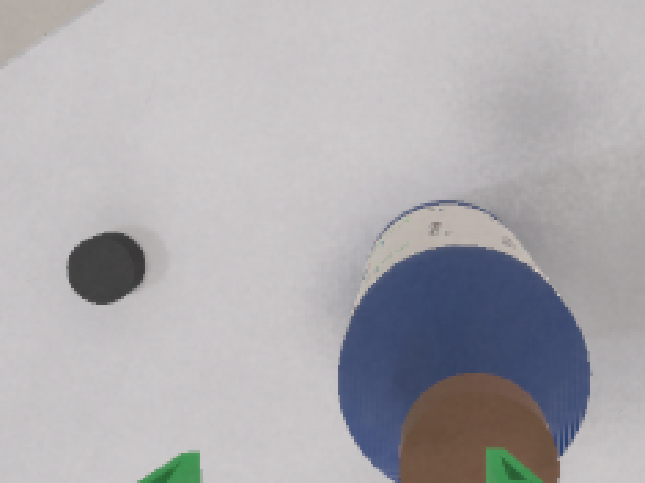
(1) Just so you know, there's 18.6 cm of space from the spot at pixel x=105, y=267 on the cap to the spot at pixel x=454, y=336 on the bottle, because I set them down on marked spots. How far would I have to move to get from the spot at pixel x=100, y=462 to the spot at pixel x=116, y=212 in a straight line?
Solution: 9.9 cm
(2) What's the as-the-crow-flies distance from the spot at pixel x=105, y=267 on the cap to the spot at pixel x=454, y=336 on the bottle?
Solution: 18.6 cm
